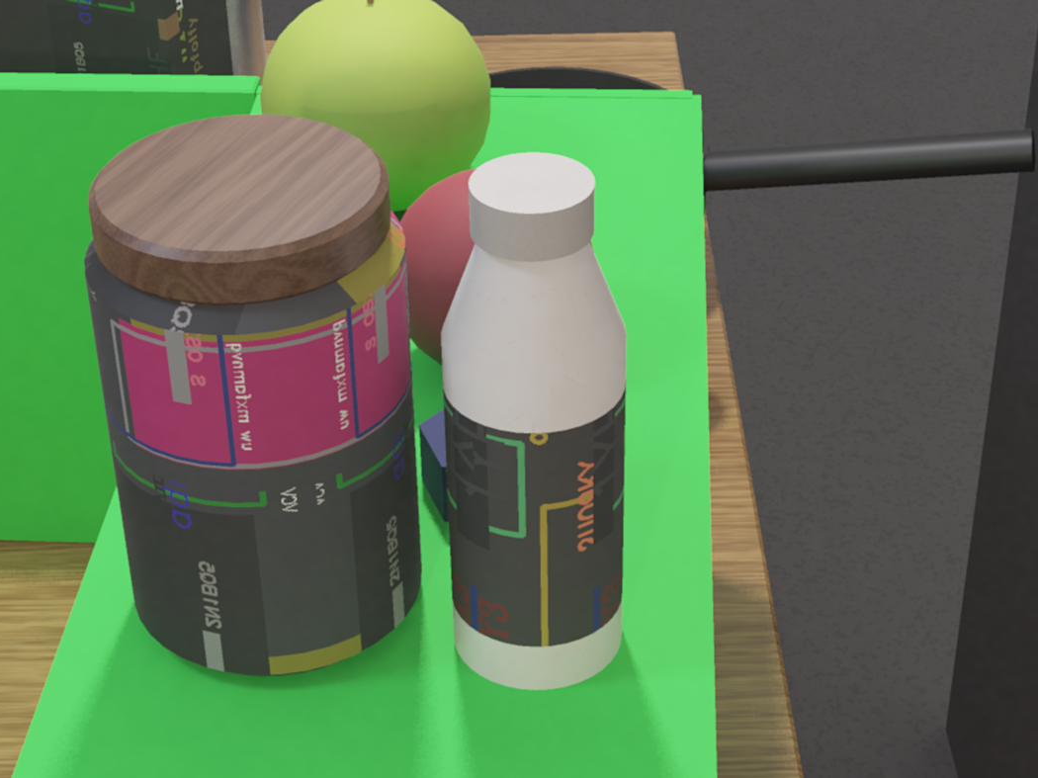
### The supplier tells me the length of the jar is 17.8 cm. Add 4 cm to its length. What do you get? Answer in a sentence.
Going by the figure you gave, it's 21.8 cm.

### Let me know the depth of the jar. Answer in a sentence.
The jar is at a depth of 62.2 cm.

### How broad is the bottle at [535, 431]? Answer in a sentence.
The span of the bottle at [535, 431] from edge to edge is 5.4 cm.

